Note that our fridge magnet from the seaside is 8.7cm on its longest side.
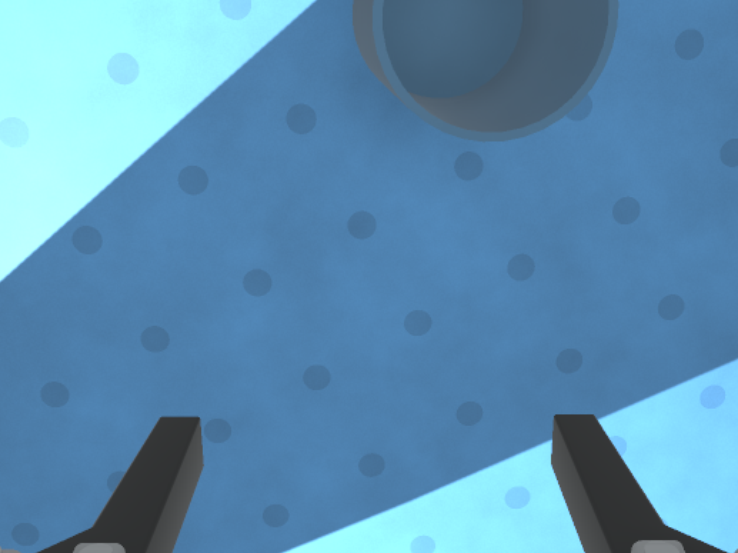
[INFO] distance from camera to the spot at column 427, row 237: 38.5cm.
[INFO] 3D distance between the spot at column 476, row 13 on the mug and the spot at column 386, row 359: 16.2cm.
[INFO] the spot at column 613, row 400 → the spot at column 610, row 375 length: 1.4cm.
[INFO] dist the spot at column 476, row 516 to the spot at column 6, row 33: 31.4cm.
